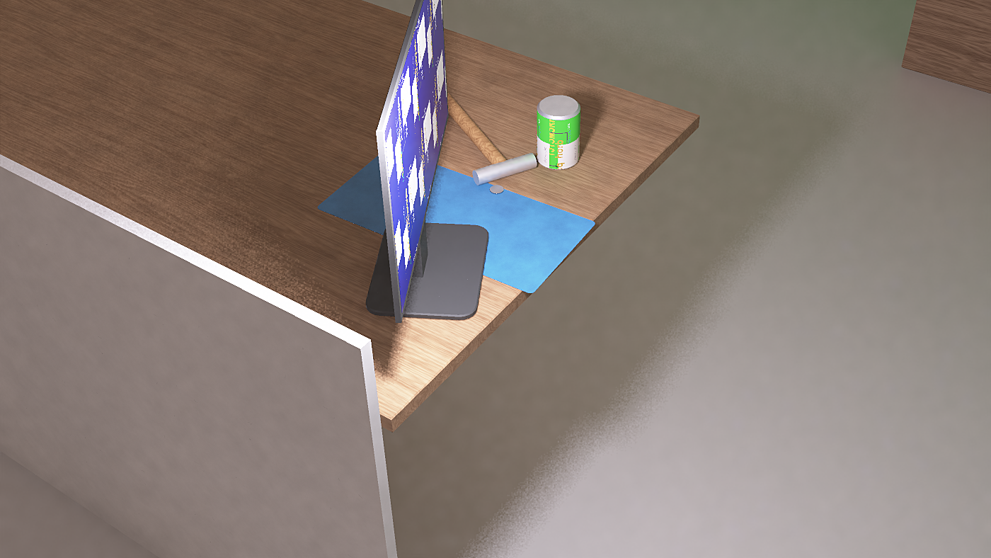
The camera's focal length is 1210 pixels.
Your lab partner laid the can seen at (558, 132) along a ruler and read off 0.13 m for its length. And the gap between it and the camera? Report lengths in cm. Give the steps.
Actual span ≈ 13.0 cm (as stated)
Endpoints: (558, 95), (558, 169)
Apparent span = 169 − 95 = 74 px
Distance from the camera = focal length × actual span / apparent span = 1210 × 13.0 / 74 = 212.6 cm
